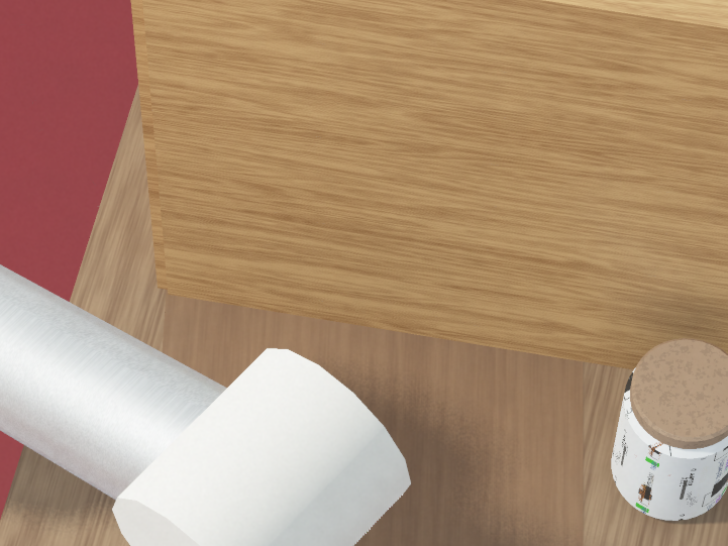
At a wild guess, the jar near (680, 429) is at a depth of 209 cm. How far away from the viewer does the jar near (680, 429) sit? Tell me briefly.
I'd estimate 195 cm.

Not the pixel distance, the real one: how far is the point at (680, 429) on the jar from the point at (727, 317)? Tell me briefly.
About 10 cm, straight-line.

